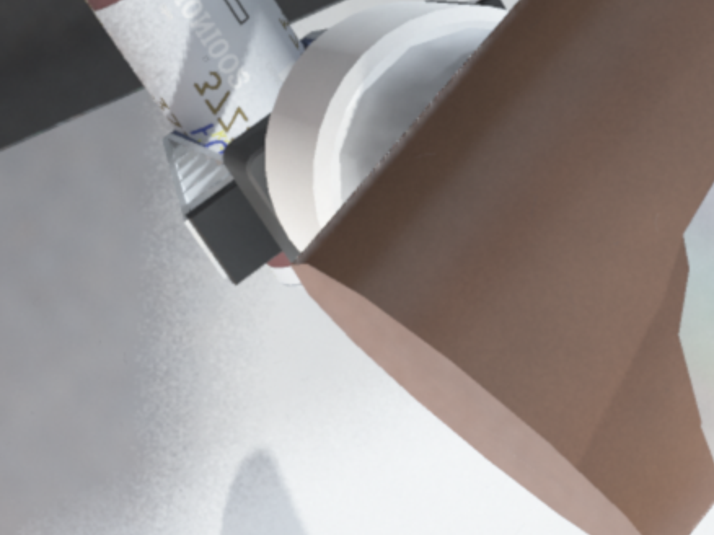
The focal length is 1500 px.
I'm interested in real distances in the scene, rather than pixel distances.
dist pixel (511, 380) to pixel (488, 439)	5.2 cm
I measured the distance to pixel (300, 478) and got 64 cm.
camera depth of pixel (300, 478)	64 cm
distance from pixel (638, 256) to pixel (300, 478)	42.5 cm
